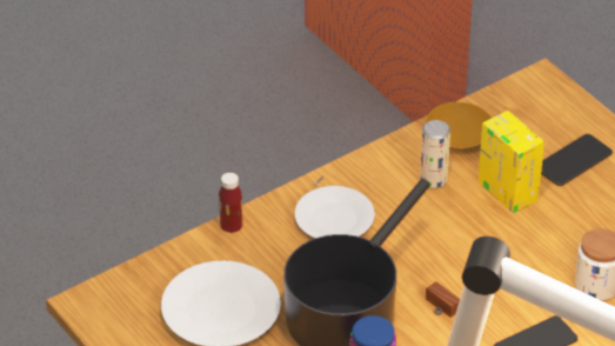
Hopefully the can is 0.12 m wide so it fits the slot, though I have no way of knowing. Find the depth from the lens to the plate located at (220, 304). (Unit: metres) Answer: 3.86
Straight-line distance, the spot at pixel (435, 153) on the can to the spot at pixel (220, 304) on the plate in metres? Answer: 0.51
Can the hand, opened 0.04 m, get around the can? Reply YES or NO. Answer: NO
